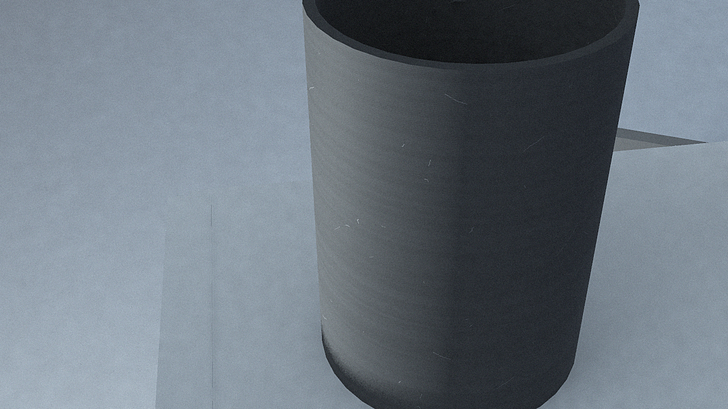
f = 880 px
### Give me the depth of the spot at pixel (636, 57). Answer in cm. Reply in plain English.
The distance between the lens and the spot at pixel (636, 57) is 298.1 centimeters.

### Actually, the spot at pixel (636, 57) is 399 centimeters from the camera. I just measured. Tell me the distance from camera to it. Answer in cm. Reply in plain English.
The range from the camera to the spot at pixel (636, 57) is 399 centimeters.

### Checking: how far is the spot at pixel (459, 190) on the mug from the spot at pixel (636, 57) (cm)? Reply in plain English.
Straight-line distance, the spot at pixel (459, 190) on the mug to the spot at pixel (636, 57): 397.3 centimeters.

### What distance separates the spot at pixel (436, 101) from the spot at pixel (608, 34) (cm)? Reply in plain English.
Measured point to point, the spot at pixel (436, 101) and the spot at pixel (608, 34) are 5.6 centimeters apart.

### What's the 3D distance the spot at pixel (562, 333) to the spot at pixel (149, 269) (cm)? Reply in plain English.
Measured in 3D, the distance from the spot at pixel (562, 333) to the spot at pixel (149, 269) is 264.5 centimeters.

